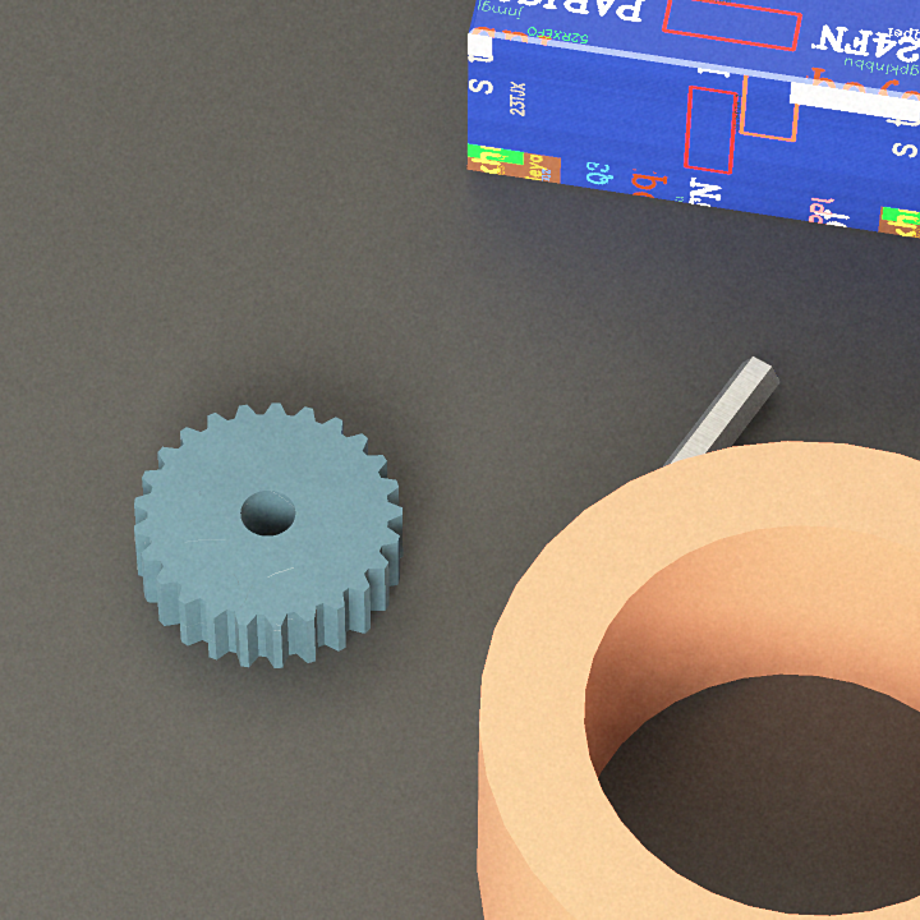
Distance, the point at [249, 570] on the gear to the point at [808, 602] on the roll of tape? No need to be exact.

0.1 m.

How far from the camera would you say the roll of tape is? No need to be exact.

0.92 m.

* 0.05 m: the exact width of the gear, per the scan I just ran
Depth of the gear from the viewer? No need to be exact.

0.99 m.

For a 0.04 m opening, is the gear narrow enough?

No.

